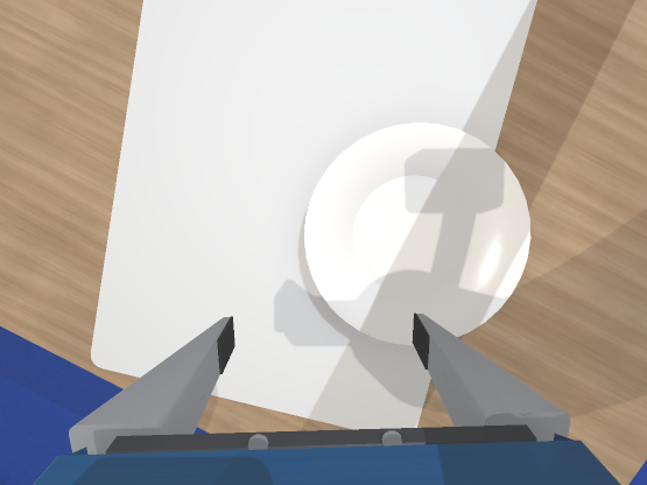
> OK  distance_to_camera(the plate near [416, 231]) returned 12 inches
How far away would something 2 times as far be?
24 inches
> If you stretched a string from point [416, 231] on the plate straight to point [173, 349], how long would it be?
approx. 9.9 inches
